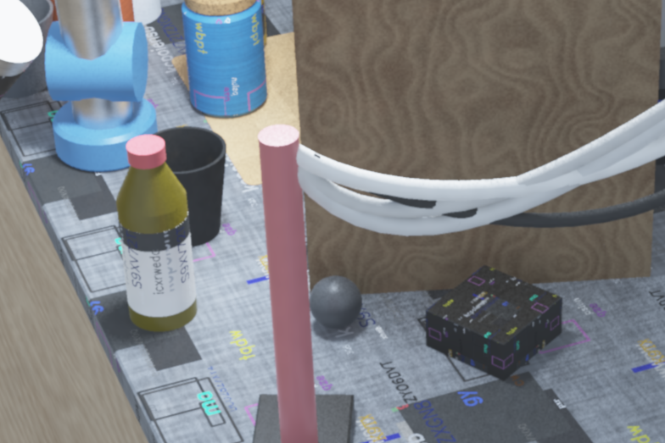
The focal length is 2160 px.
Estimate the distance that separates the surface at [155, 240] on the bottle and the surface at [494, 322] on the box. ~0.27 m
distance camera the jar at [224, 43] ~1.98 m
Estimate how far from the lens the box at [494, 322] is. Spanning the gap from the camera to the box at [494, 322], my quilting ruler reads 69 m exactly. 69 m can't be right. It looks like about 1.68 m.
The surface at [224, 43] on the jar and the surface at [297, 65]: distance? ~0.33 m
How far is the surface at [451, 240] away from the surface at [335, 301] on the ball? ~0.11 m
